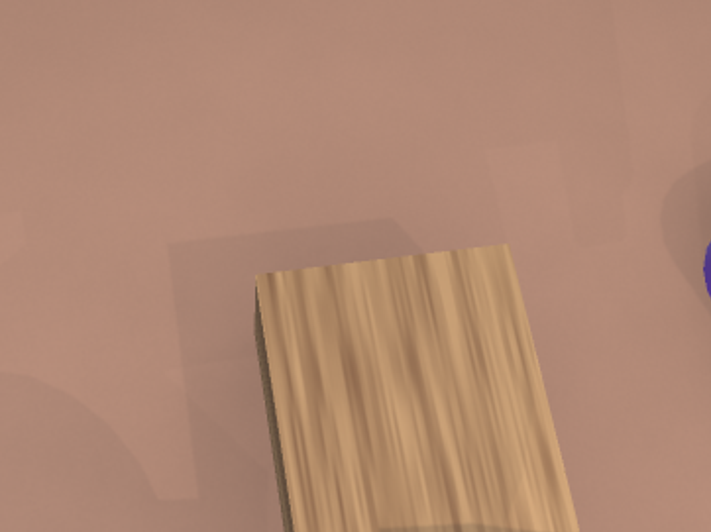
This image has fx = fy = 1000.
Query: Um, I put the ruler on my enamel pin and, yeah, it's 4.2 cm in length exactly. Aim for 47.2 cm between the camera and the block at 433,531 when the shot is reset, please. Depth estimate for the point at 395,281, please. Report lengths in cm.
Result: Around 14.9 cm.
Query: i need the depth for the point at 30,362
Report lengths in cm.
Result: Around 16.6 cm.
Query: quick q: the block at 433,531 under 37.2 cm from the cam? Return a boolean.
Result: True
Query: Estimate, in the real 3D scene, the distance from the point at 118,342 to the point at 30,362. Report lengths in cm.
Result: Around 1.5 cm.
